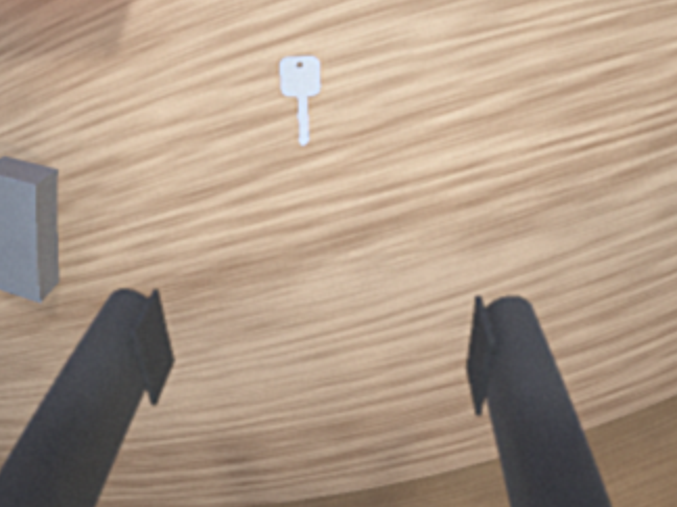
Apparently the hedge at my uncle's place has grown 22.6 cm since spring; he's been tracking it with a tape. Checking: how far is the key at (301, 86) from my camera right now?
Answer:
29.5 cm
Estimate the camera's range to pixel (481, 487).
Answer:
45.6 cm
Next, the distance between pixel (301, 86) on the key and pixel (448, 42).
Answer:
8.5 cm
